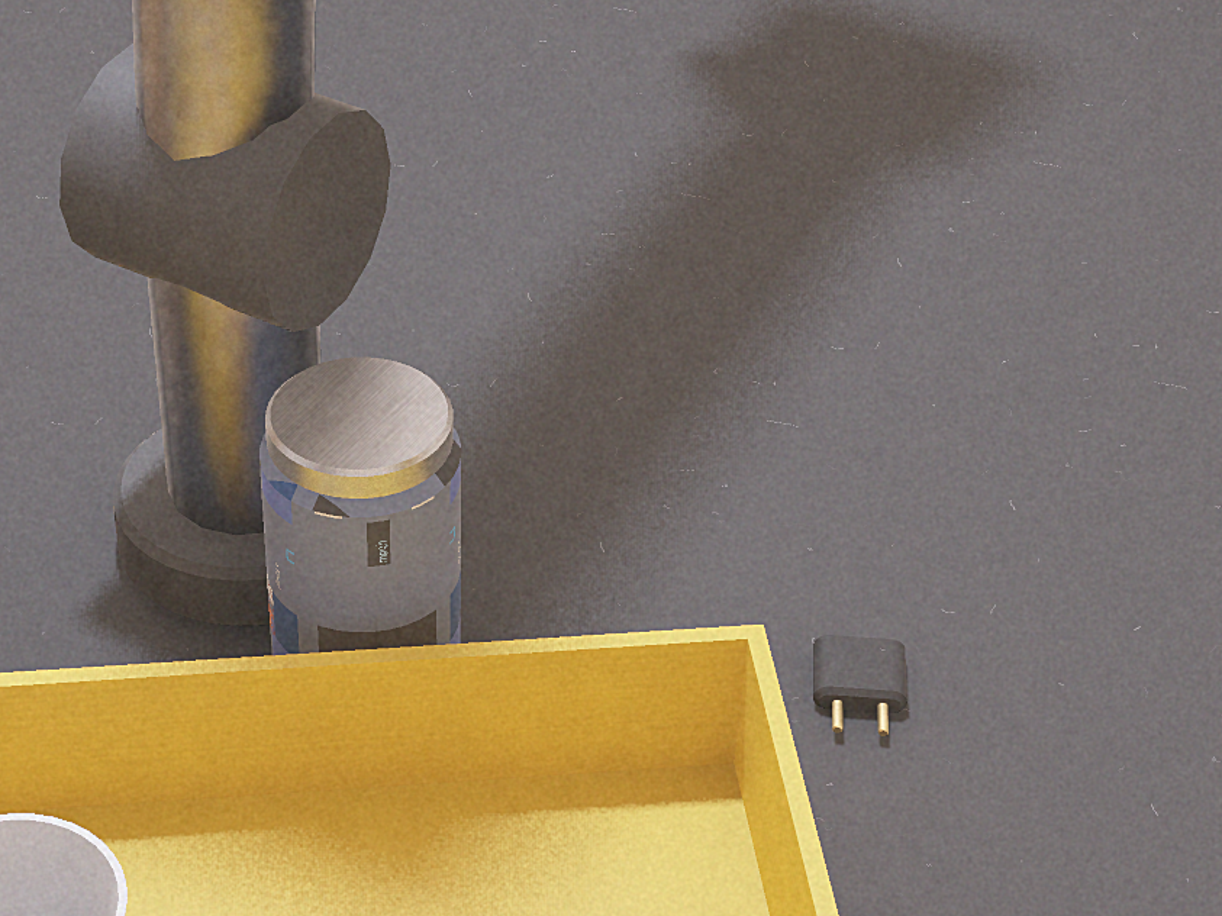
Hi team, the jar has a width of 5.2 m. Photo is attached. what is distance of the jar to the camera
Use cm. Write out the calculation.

5.2 m can't be right, so I'll go by the picture.
Physical size ≈ 7.9 cm
Edges: (262, 510), (460, 497)
Apparent size = √((460 - 262)² + (510 - 497)²) = 198 px
Focal length ≈ 2650 px
Distance = focal length · physical size / apparent size = 2650 · 7.9 / 198 = 105.7 cm
